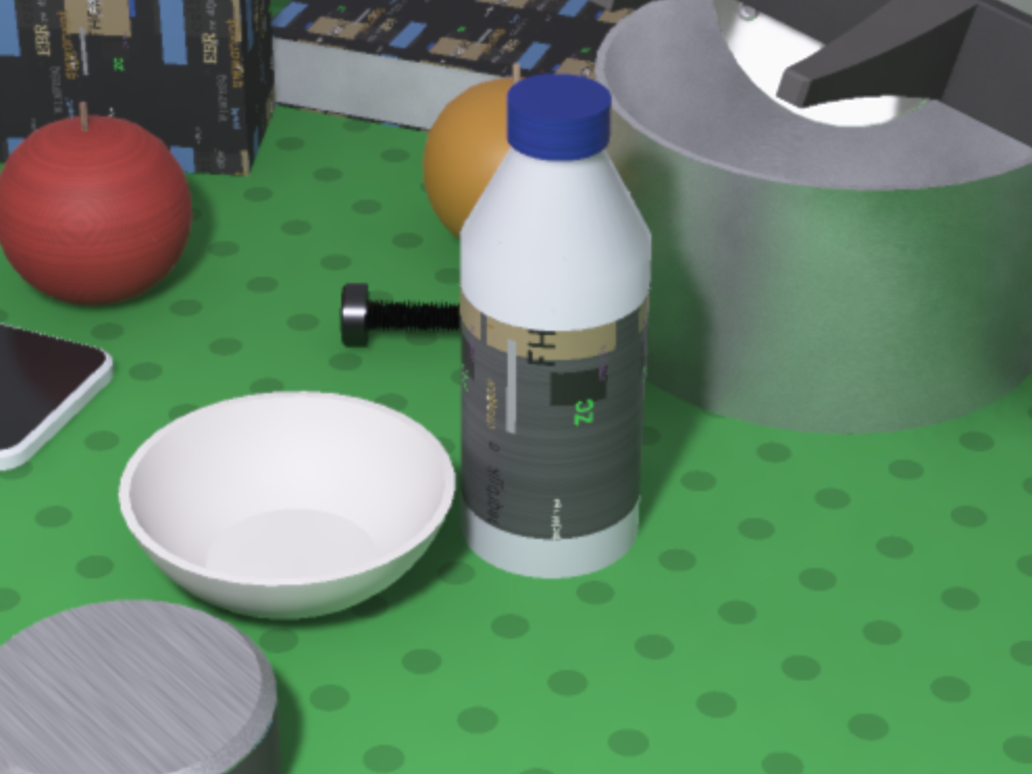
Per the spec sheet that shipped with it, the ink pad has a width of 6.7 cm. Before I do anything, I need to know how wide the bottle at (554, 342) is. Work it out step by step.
Distance ≈ 72.9 cm
Edges: (460, 325), (646, 325)
Size in the image = 646 - 460 = 186 px
Focal length ≈ 2450 px
Physical size = distance * size in the image / focal length = 72.9 * 186 / 2450 = 5.5 cm
